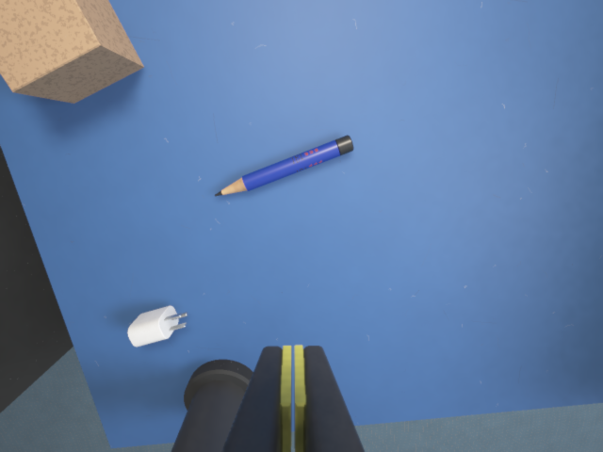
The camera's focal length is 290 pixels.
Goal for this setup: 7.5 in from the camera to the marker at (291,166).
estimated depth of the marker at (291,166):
11 in
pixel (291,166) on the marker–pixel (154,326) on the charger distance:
8.4 in
